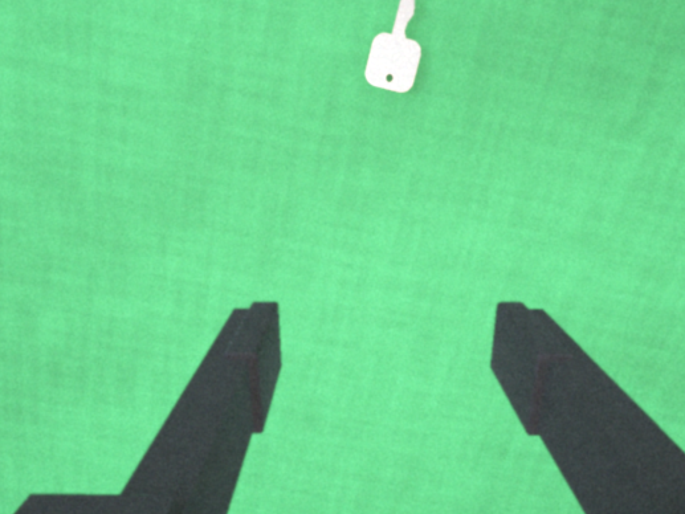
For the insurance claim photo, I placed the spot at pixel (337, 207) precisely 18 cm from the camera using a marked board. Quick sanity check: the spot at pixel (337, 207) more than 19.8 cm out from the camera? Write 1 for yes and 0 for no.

0

